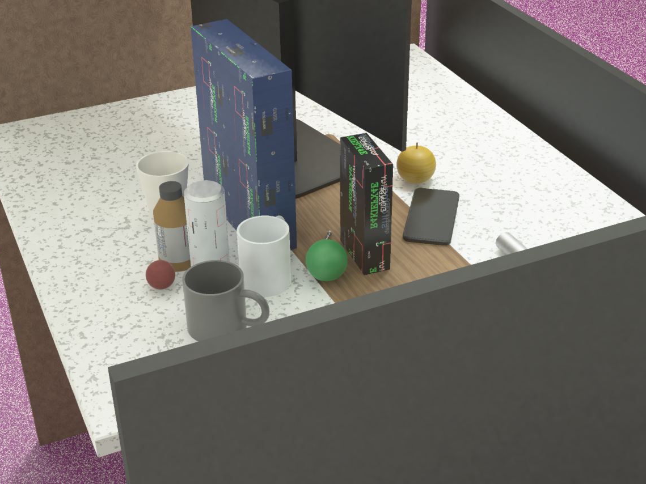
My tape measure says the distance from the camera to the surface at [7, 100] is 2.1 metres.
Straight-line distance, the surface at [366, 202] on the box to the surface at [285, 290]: 0.2 metres.
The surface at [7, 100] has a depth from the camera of 2.1 metres.
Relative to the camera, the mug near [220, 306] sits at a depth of 1.5 metres.
